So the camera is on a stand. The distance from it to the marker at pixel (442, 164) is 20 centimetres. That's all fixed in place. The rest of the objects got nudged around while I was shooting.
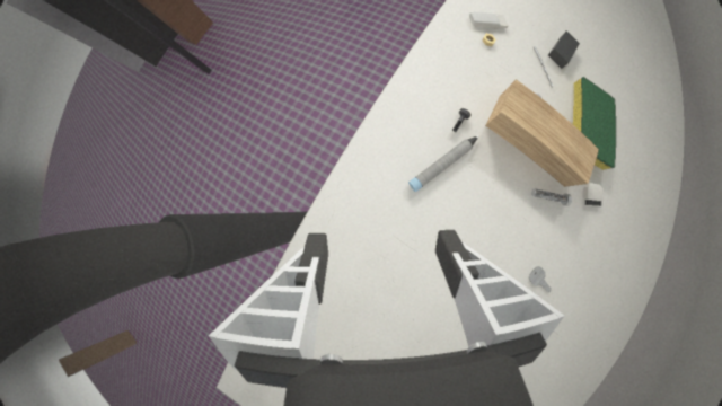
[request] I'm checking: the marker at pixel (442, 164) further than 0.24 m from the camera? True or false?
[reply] false
